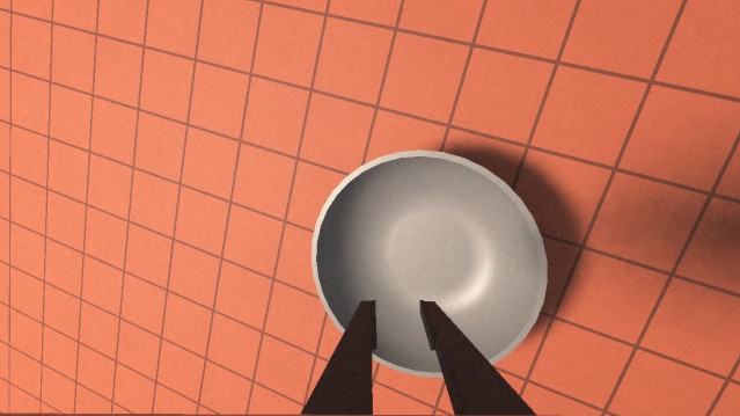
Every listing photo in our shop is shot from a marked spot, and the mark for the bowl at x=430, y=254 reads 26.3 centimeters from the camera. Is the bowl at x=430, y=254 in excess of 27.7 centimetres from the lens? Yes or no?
No
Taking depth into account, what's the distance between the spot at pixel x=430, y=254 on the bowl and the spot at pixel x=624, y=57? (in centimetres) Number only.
16
